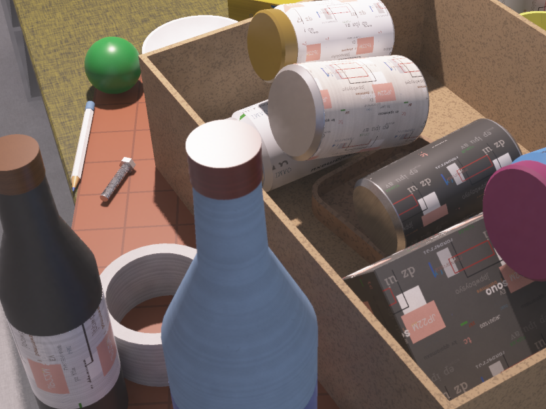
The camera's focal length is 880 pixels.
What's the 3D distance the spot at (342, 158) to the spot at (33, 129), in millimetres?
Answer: about 1582 millimetres
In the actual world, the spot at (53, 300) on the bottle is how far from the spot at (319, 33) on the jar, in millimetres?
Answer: about 313 millimetres
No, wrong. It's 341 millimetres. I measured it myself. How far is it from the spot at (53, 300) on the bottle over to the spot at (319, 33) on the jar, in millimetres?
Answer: 341 millimetres
